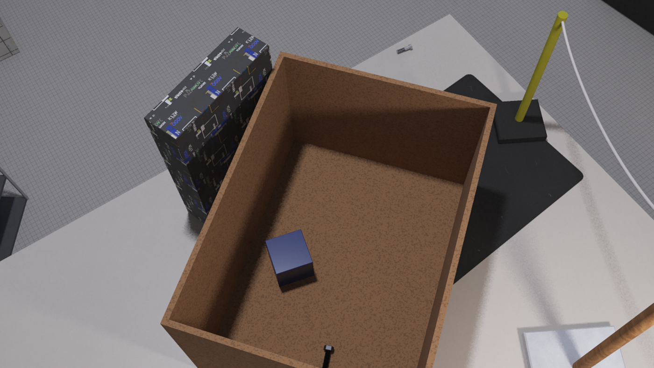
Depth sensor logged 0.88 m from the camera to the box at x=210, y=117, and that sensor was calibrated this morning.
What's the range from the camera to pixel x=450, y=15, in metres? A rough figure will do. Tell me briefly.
1.28 m from the camera.

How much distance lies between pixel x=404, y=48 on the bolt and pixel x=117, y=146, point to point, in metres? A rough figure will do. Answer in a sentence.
It comes to 1.21 m.

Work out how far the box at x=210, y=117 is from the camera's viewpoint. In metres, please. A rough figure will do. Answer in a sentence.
You said it's 0.88 m.

